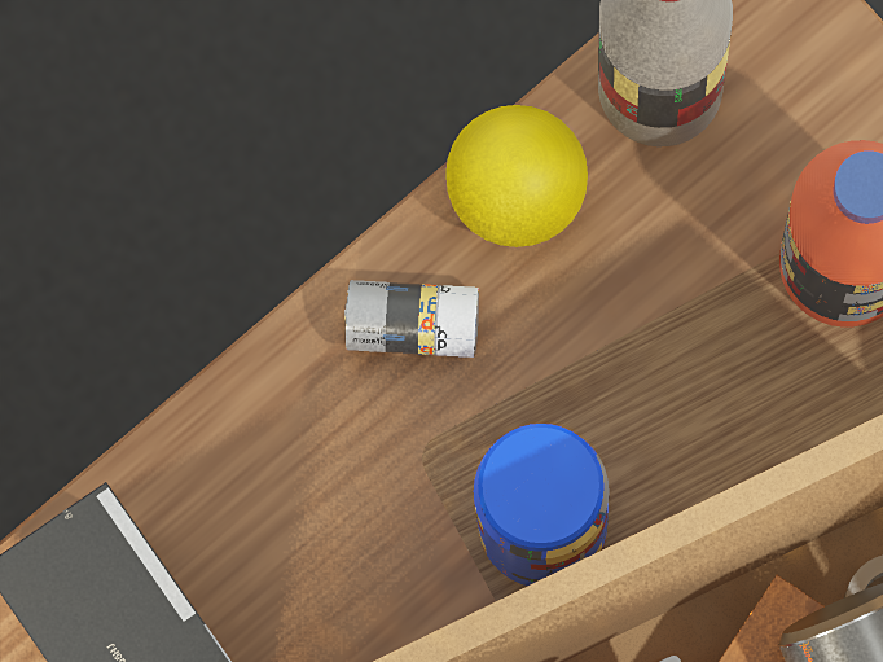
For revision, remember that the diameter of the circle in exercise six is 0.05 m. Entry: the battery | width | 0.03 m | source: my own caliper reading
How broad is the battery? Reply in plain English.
The physical width of the battery comes out to 0.03 m.
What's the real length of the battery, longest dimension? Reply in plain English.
The longest visible dimension of the battery is 0.06 m.
